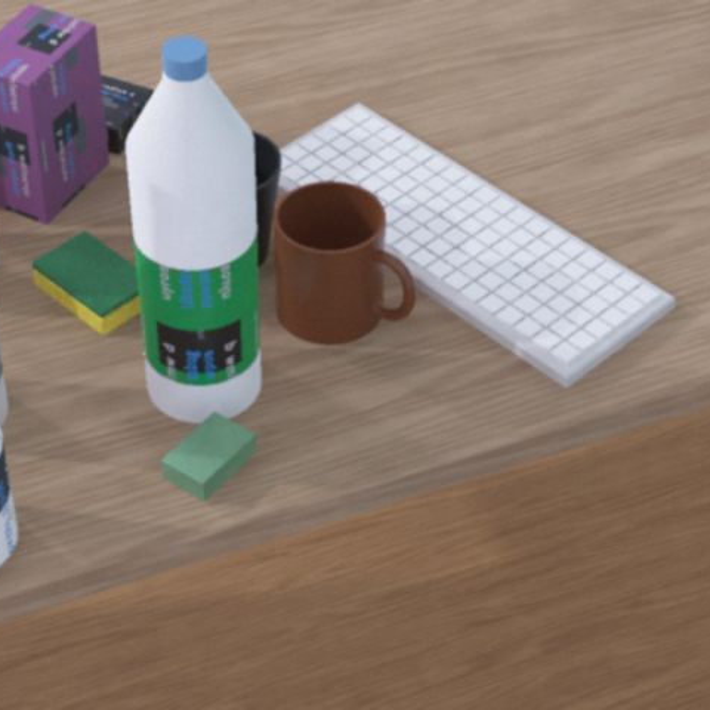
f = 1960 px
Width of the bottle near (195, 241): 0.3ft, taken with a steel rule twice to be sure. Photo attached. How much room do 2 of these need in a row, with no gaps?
0.6ft.
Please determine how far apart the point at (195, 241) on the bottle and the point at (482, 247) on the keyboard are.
1.2ft.
